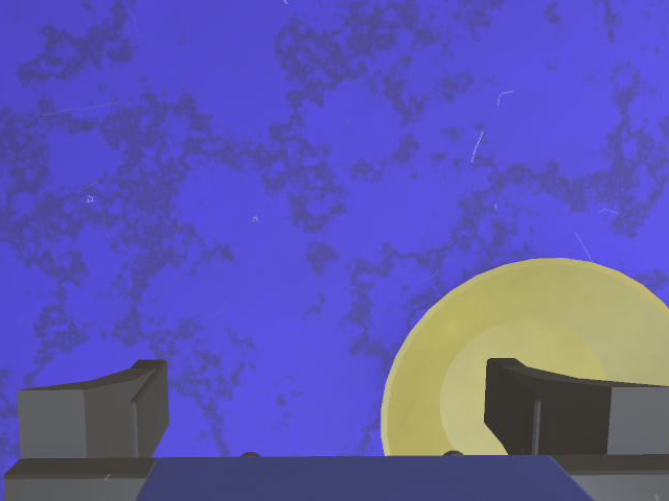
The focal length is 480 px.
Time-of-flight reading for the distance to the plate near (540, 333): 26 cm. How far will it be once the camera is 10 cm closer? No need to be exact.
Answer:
16 cm
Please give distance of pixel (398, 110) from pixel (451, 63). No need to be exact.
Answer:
approximately 3 cm
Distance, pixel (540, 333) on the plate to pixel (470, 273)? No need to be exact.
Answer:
approximately 5 cm
